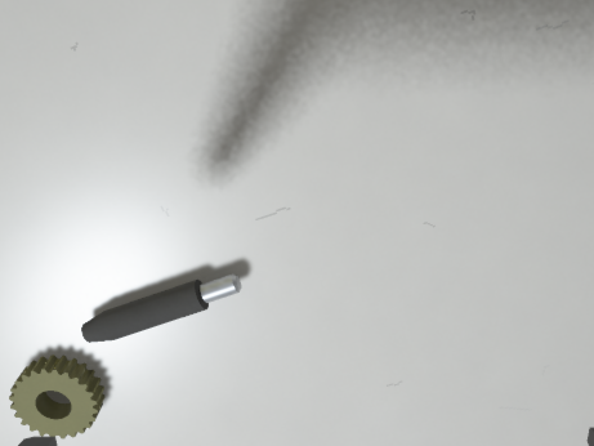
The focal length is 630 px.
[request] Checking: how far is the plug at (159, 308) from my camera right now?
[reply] 172 millimeters.
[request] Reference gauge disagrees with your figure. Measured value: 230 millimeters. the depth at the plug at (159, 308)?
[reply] 230 millimeters.
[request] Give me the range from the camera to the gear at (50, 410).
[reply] 256 millimeters.
